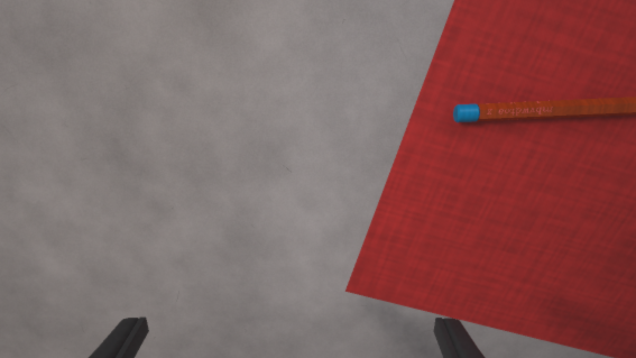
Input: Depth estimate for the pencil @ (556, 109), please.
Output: about 21.5 cm
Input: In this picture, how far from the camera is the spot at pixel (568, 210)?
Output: about 25.1 cm
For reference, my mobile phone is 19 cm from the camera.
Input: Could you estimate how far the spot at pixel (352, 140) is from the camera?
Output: about 23.8 cm
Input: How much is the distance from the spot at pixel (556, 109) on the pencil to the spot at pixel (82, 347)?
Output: about 40 cm
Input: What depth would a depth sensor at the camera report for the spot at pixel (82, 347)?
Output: about 31.7 cm
